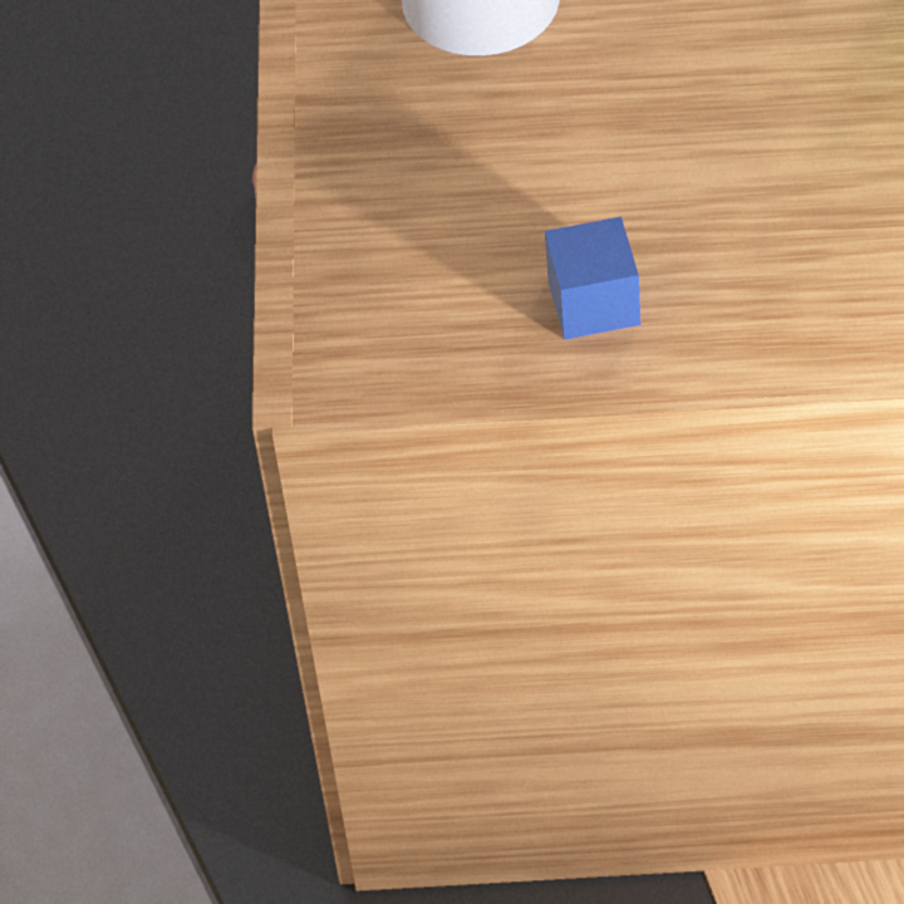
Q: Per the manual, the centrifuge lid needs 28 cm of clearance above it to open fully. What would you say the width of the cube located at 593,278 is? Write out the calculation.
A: Distance ~ 117.3 cm
Edge pixels: (550, 286), (635, 269)
Size in pixels = sqrt((635 - 550)**2 + (286 - 269)**2) = 87 px
Focal length ~ 3400 px
Physical size = distance * size in pixels / focal length = 117.3 * 87 / 3400 = 3.0 cm
